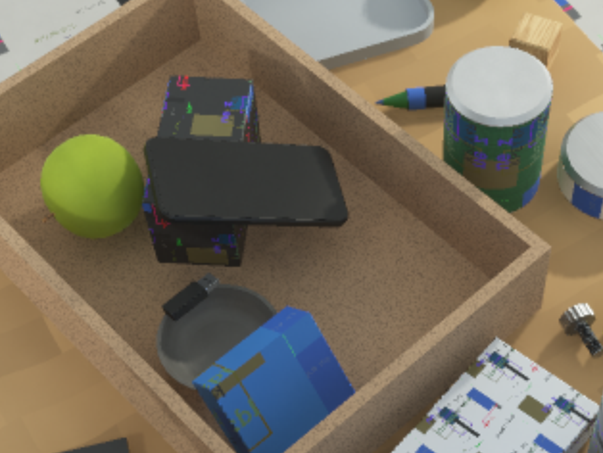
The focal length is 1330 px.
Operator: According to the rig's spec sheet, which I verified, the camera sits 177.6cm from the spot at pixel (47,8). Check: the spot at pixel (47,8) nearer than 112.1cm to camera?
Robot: No.
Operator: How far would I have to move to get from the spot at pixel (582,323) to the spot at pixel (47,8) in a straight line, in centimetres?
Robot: About 115.3cm.
